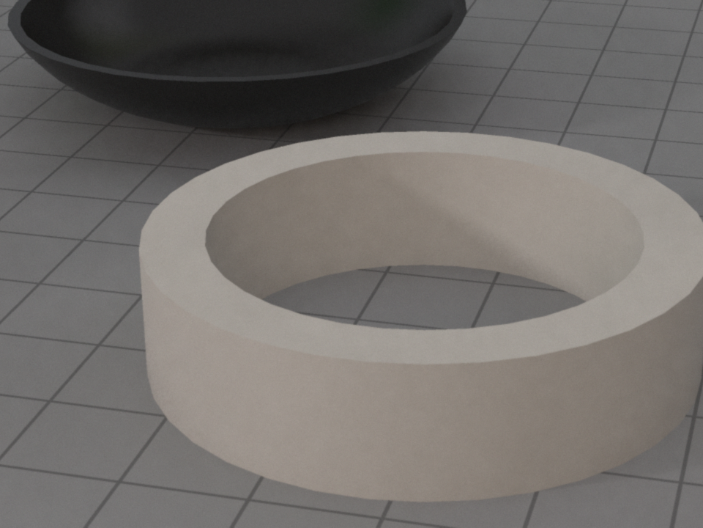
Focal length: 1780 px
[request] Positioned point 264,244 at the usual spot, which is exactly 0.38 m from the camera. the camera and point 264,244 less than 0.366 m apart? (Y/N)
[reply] N
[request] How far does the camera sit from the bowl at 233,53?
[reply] about 0.524 m
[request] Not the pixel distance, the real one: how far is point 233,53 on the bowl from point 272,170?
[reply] about 0.152 m
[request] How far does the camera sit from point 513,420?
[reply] about 0.305 m
